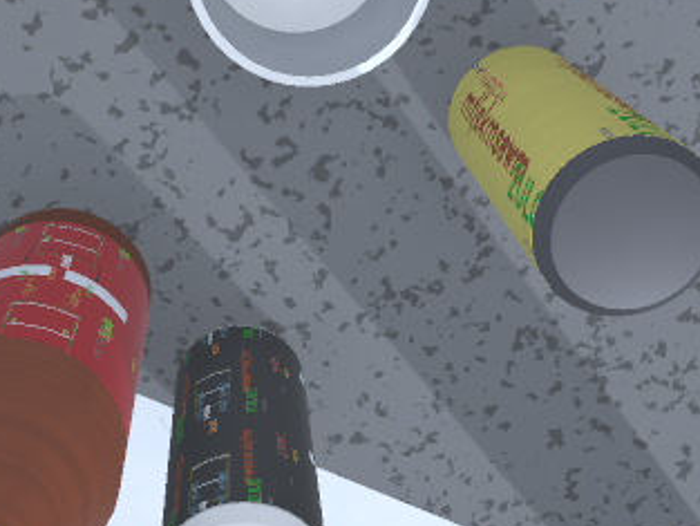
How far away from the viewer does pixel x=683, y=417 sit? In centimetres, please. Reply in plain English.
That's 48.9 centimeters.
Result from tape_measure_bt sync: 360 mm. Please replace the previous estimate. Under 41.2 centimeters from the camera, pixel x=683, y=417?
Yes.
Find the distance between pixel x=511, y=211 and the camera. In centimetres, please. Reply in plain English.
24.4 centimeters.
